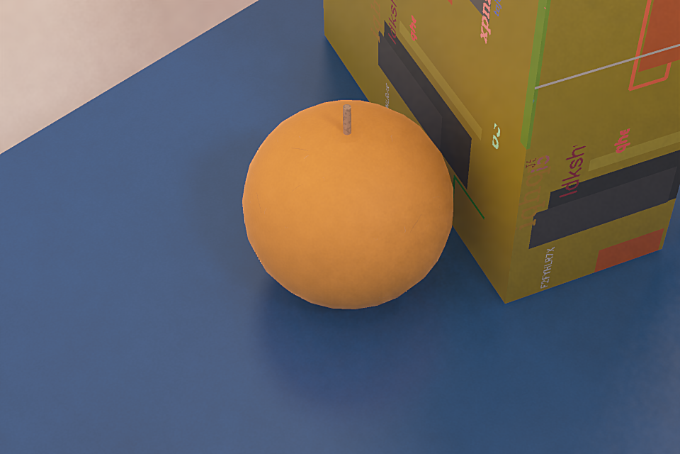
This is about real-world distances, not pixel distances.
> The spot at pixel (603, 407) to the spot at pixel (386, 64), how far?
around 148 millimeters
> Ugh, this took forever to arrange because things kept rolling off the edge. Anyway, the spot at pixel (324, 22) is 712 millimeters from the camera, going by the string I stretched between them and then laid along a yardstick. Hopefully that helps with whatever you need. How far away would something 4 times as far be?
2848 millimeters
